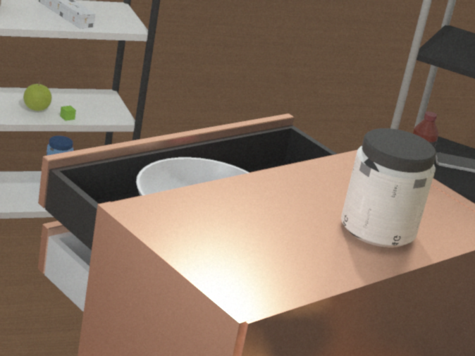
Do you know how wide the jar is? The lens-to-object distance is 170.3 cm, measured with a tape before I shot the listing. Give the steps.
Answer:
Distance = 170.3 cm (given)
Edge pixels: (351, 177), (427, 198)
Span in the image = √((427 − 351)² + (198 − 177)²) = 79 px
Focal length ≈ 1160 px
Real span = distance × span in the image ÷ focal length = 170.3 × 79 ÷ 1160 = 11.6 cm
